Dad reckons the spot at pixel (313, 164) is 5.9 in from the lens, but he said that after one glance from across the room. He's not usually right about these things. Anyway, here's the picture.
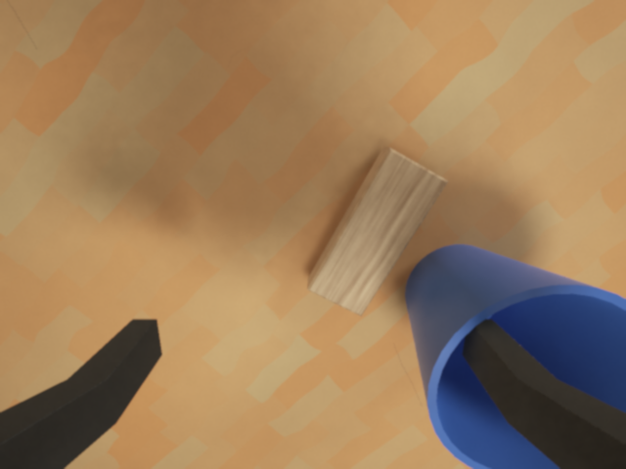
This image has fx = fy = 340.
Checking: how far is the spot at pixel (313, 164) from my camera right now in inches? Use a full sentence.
The depth at the spot at pixel (313, 164) is 6.6 in.
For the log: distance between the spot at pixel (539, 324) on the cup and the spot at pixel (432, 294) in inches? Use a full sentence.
The straight-line distance between the spot at pixel (539, 324) on the cup and the spot at pixel (432, 294) is 2.4 in.
